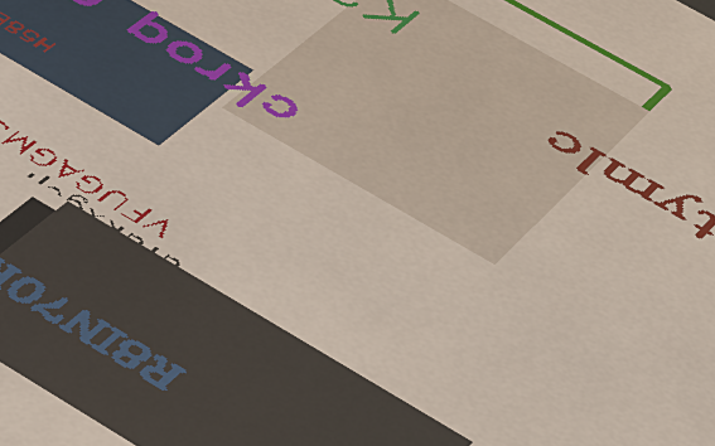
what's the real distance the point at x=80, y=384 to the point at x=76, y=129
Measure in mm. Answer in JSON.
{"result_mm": 44}
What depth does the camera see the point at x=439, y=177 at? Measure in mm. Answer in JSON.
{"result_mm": 397}
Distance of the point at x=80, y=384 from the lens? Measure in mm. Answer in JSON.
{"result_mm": 351}
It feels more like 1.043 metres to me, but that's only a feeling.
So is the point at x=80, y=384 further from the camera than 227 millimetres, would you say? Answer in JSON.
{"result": true}
